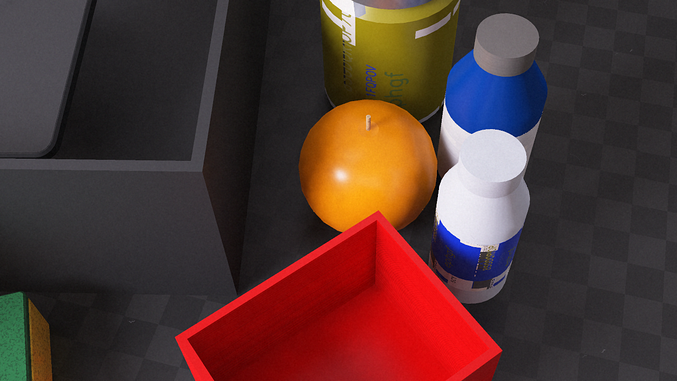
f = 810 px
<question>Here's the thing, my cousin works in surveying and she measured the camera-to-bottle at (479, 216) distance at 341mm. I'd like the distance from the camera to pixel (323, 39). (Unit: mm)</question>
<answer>435mm</answer>
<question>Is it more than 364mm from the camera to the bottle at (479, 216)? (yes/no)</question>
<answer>No</answer>
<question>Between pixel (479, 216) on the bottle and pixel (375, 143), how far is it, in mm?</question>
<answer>65mm</answer>
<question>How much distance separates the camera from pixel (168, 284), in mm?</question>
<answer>399mm</answer>
